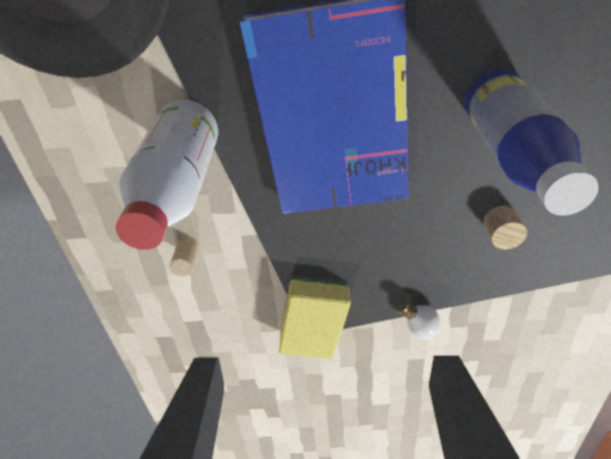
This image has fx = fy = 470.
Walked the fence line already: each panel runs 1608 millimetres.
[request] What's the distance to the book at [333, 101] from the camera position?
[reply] Approximately 373 millimetres.
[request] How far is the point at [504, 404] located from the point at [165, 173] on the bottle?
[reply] Approximately 609 millimetres.
